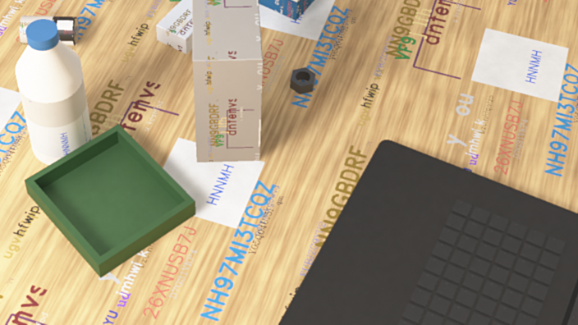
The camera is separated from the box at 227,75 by 100 centimeters.
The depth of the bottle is 101 centimeters.
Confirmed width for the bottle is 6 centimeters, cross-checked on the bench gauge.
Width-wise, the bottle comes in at 6 centimeters.
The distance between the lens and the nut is 114 centimeters.
